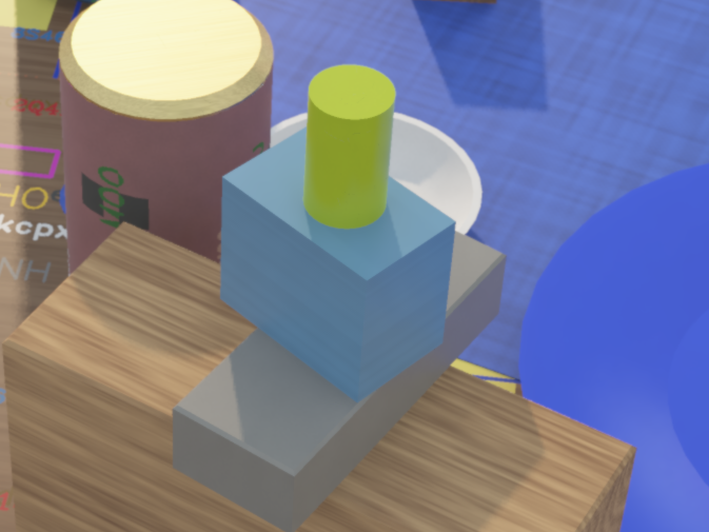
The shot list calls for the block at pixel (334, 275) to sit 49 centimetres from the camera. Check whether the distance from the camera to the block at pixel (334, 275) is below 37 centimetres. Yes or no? No.
